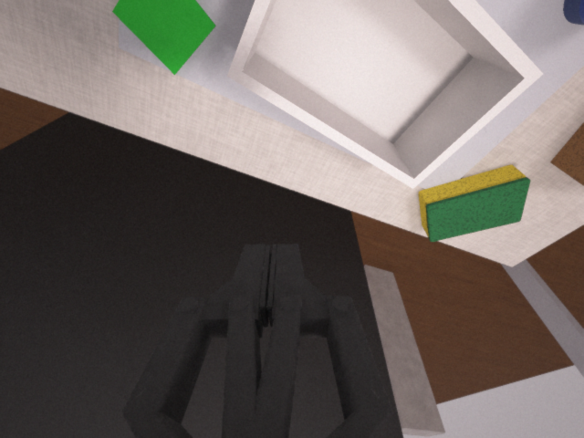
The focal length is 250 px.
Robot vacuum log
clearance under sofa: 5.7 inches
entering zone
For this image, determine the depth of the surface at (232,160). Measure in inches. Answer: 11.2 inches.
